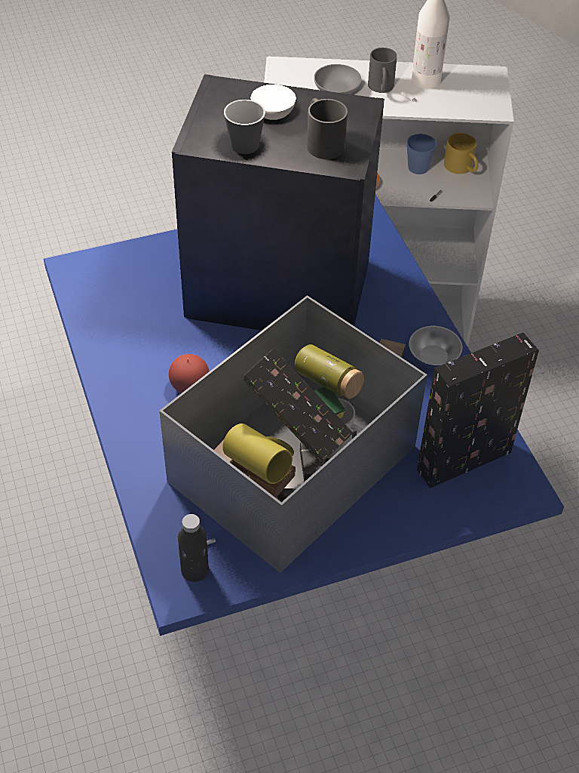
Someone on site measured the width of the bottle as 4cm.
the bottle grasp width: 4cm
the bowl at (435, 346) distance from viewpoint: 204cm
